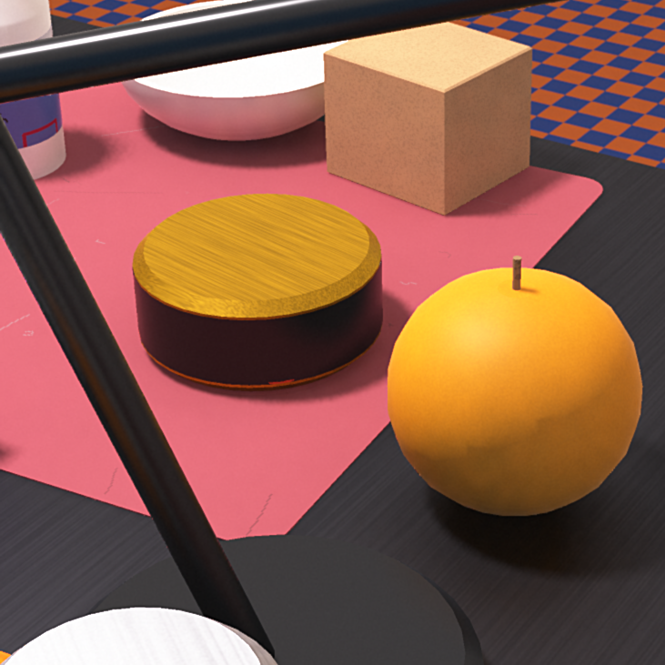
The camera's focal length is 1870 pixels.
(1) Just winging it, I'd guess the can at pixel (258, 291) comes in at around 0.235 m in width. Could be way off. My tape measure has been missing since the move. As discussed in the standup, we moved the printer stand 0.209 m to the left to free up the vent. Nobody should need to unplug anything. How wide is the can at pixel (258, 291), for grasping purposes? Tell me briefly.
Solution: 0.083 m
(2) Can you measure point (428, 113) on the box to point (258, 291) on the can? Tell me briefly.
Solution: Somewhere around 0.136 m.
